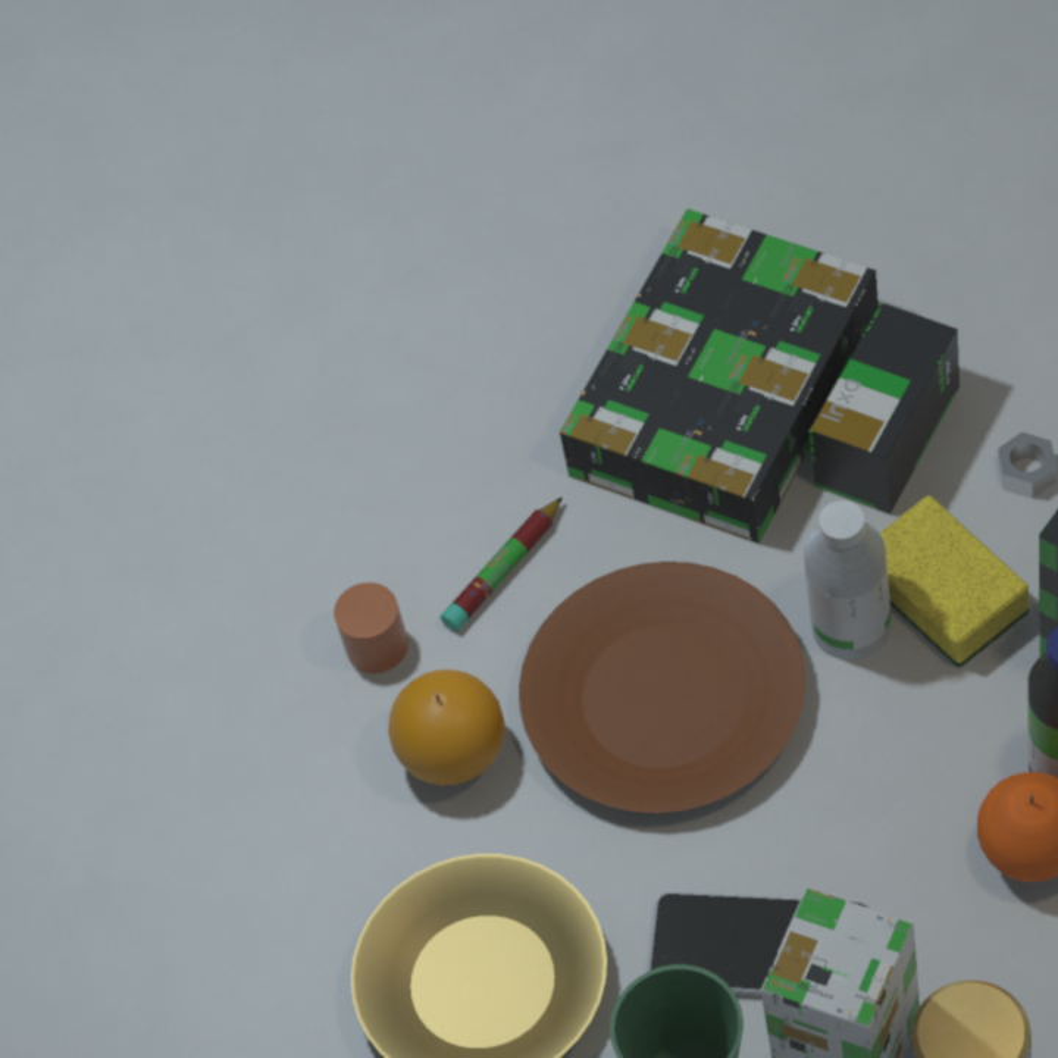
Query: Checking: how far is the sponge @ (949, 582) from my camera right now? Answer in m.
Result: Looks like 2.46 m.
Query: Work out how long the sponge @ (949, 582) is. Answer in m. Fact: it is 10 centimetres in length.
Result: It's 0.1 m long.
